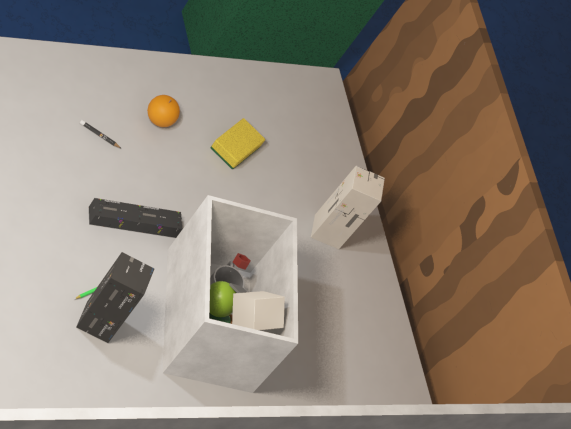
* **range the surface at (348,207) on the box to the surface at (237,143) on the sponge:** 0.3 m.
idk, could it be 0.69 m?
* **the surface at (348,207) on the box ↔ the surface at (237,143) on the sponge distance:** 0.3 m.
